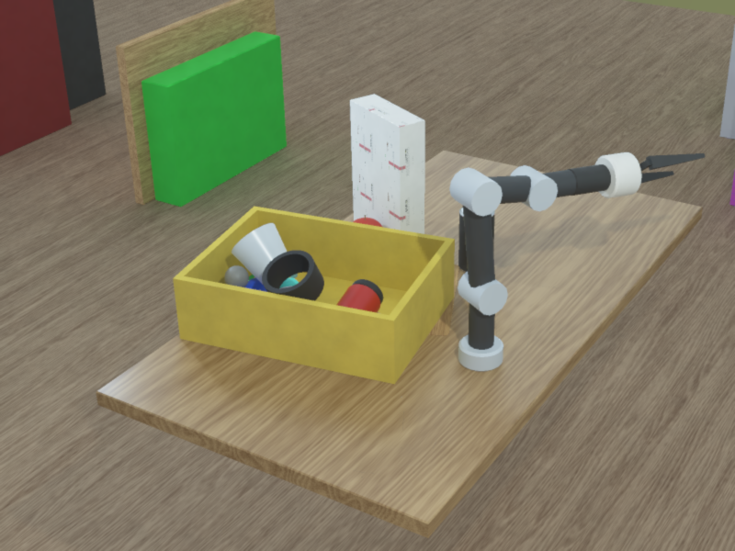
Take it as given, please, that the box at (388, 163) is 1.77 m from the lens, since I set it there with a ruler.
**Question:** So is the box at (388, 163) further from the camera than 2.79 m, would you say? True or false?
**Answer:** False

